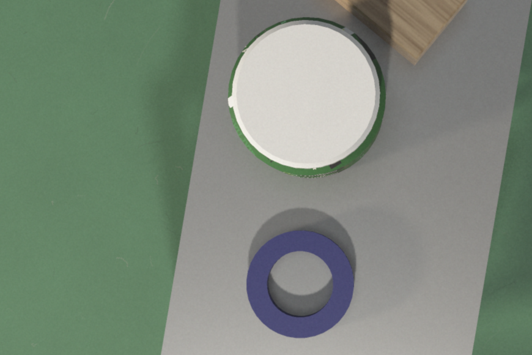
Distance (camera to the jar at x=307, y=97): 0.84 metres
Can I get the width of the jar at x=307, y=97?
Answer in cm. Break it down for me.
Depth = 84.0 cm (as stated)
Edge pixels: (231, 78), (382, 116)
Span in the image = √((382 − 231)² + (116 − 78)²) = 156 px
Focal length ≈ 2370 px
True span = depth × span in the image / focal length = 84.0 × 156 / 2370 = 5.5 cm
